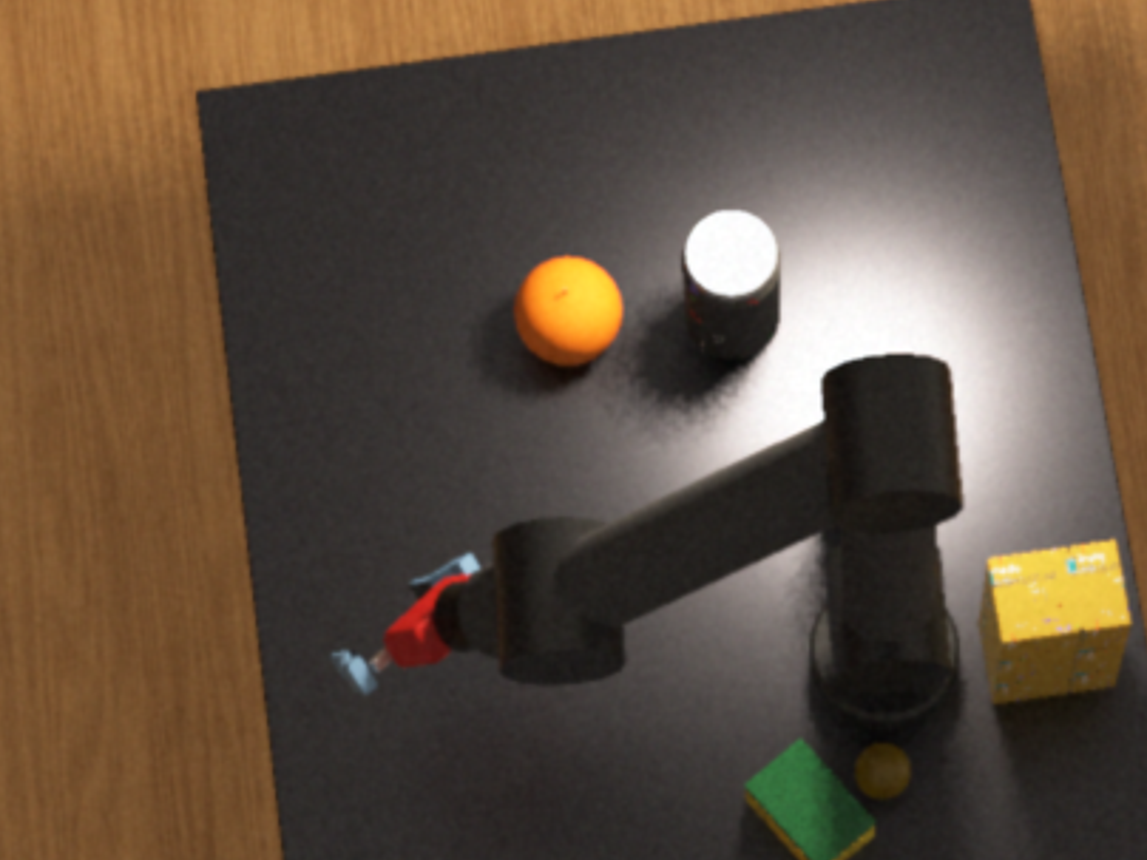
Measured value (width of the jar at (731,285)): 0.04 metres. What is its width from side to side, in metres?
0.04

